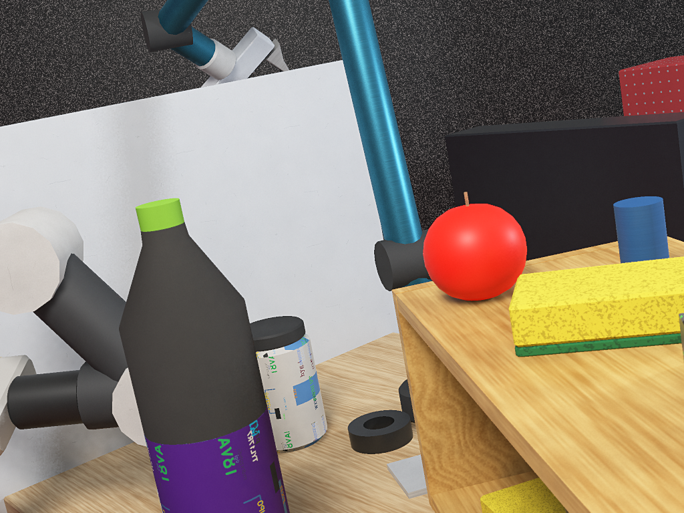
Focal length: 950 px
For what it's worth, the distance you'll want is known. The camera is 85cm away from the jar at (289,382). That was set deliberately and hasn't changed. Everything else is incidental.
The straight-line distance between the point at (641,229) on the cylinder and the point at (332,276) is 56.4cm.
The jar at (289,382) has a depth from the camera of 85cm.
